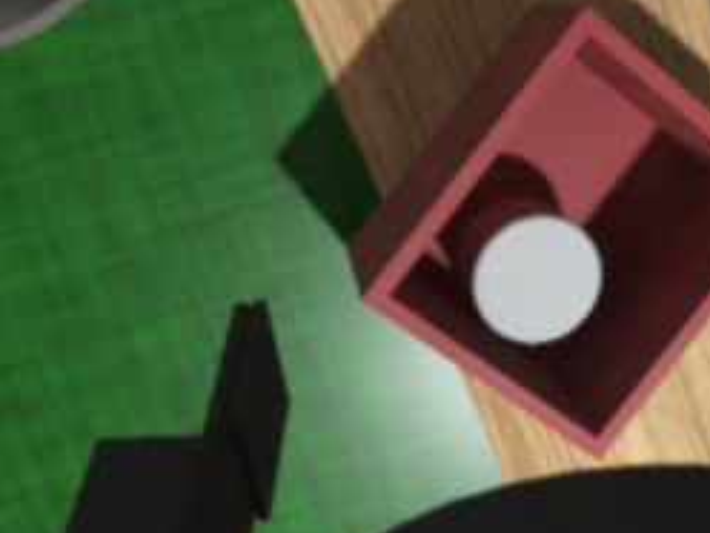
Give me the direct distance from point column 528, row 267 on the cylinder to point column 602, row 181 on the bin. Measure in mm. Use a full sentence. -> The 3D distance between point column 528, row 267 on the cylinder and point column 602, row 181 on the bin comes to 52 millimeters.
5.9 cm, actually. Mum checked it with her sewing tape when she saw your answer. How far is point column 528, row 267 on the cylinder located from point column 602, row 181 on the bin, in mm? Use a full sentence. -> A string stretched from point column 528, row 267 on the cylinder to point column 602, row 181 on the bin would measure 59 millimeters.
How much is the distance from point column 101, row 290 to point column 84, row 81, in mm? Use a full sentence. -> The Euclidean distance from point column 101, row 290 to point column 84, row 81 measures 79 millimeters.
